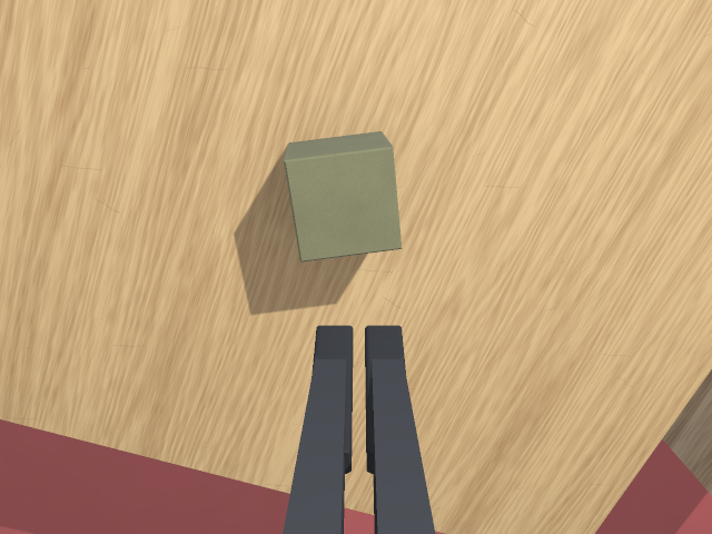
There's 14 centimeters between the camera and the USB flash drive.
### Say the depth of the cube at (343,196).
23.1 centimeters, roughly.

